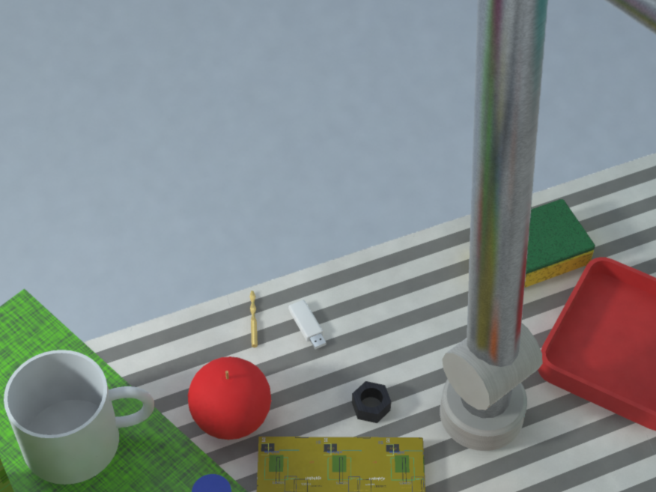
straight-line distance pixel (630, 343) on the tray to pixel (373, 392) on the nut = 25.6 centimeters
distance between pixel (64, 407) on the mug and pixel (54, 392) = 2.1 centimeters
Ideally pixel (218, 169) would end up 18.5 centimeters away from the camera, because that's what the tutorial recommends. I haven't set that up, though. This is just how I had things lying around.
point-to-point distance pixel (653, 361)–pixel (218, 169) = 149.7 centimeters
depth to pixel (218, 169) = 261 centimeters
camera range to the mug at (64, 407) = 120 centimeters
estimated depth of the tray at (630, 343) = 124.8 centimeters
